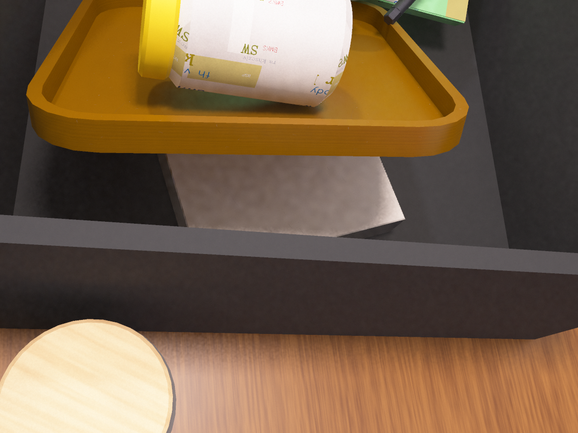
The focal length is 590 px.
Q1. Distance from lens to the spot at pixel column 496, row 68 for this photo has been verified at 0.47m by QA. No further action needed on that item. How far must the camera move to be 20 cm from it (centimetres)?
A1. 27 cm

